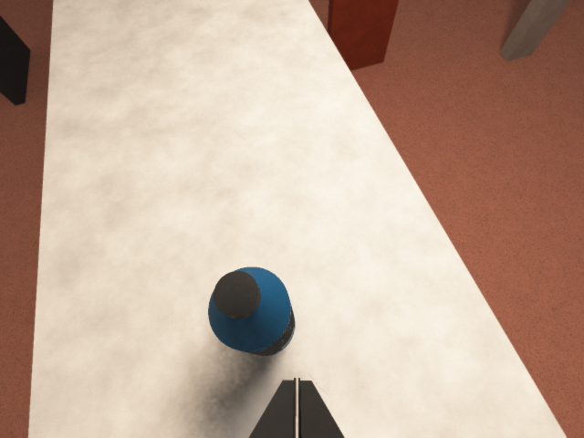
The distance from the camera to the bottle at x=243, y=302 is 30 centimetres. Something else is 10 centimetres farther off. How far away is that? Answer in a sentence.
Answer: Going by the figure you gave, it's 40 centimetres.
